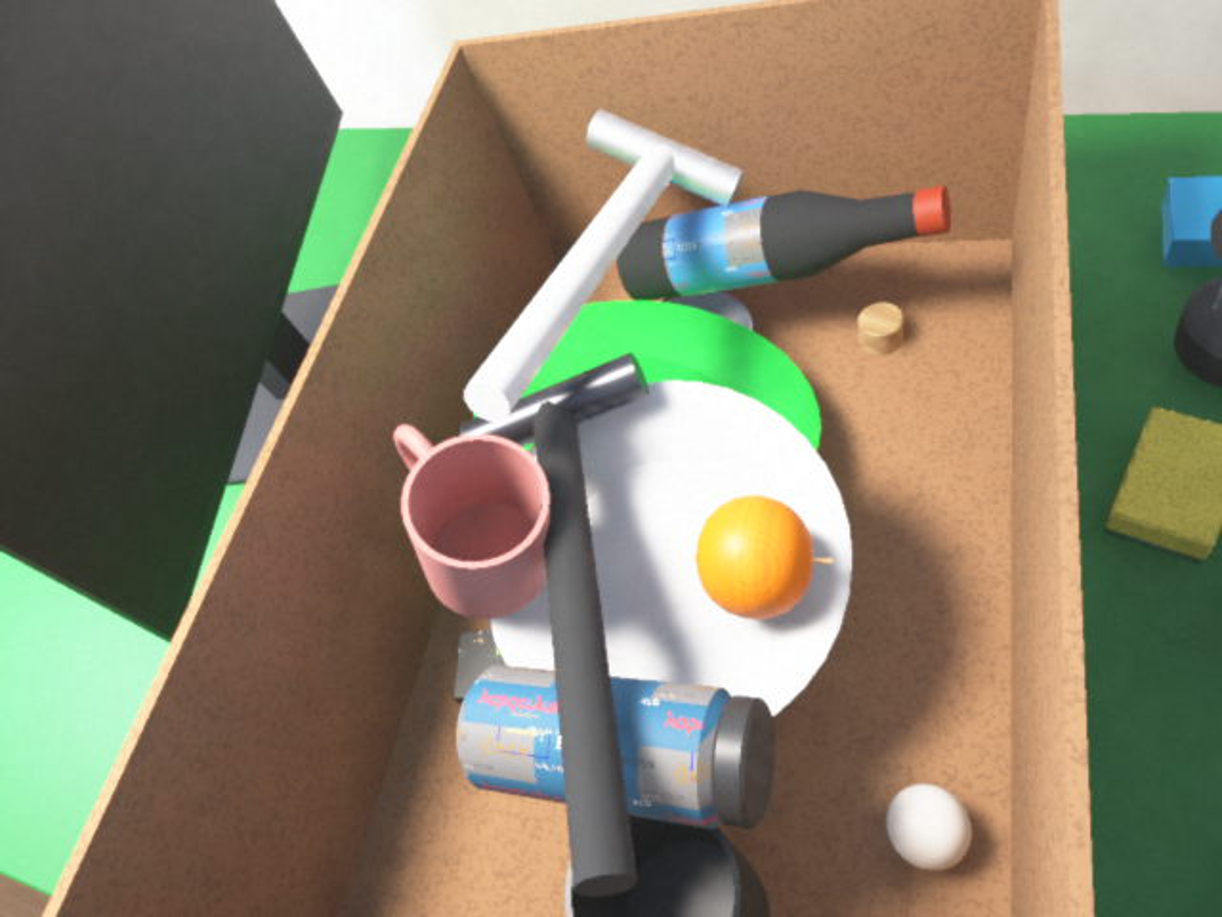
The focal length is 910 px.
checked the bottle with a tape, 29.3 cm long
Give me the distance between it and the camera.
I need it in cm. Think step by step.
Actual span ≈ 29.3 cm (from the question)
Edge pixels: (617, 271), (949, 204)
Span in pixels = √((949 - 617)² + (271 - 204)²) = 339 px
Distance from the camera = focal length × actual span / span in pixels = 910 × 29.3 / 339 = 78.7 cm
